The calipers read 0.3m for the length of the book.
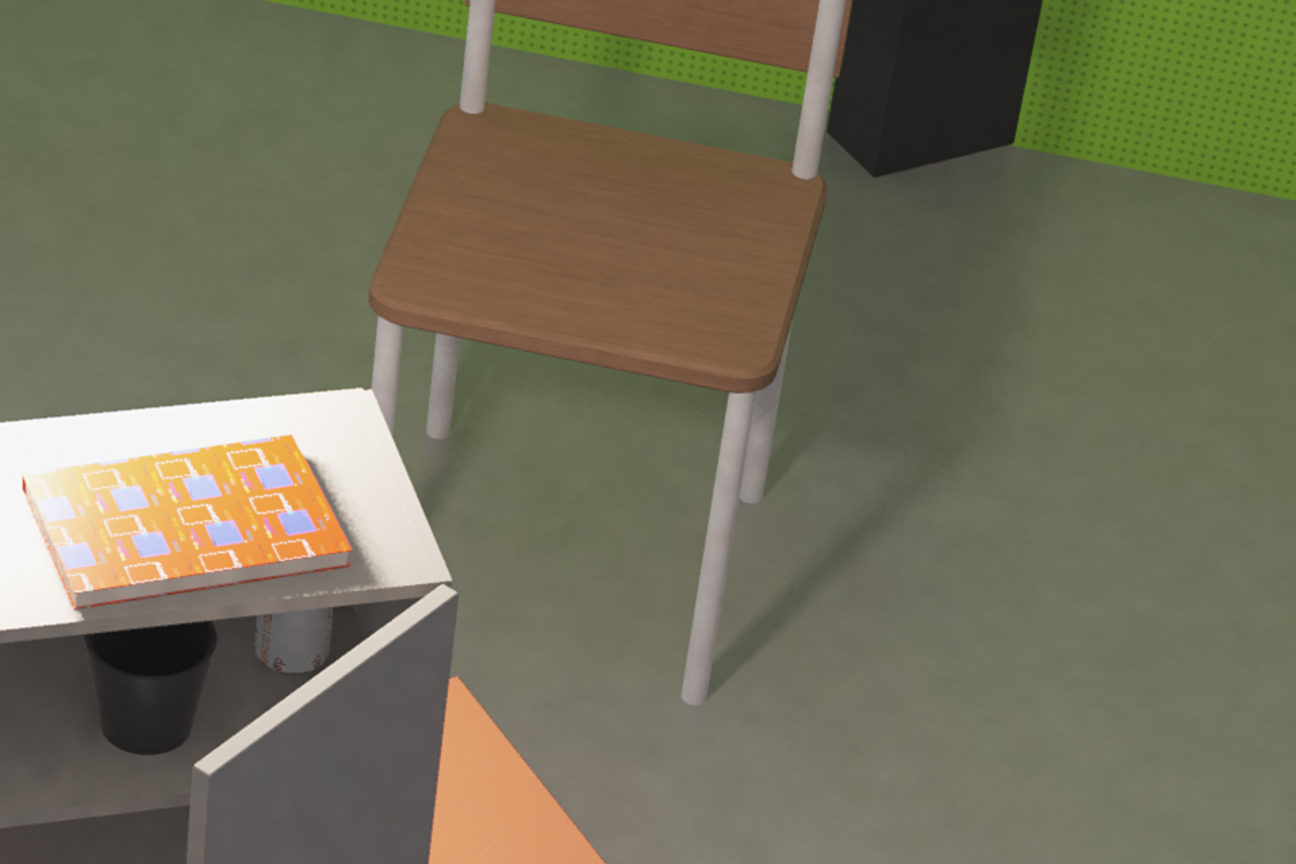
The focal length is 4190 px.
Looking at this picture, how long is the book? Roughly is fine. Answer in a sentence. The overall length of the book works out to 0.3m.
